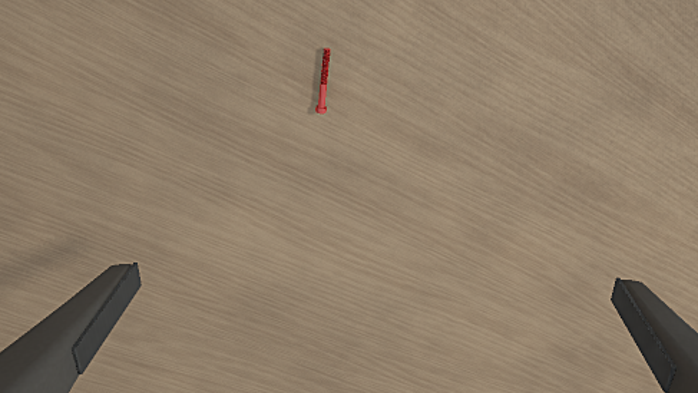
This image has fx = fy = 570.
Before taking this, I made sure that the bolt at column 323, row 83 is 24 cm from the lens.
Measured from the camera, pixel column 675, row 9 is 23.9 cm away.
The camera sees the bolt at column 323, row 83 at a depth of 24 cm.
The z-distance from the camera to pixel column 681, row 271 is 31.4 cm.
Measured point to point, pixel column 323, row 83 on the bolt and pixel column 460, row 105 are 6.2 cm apart.
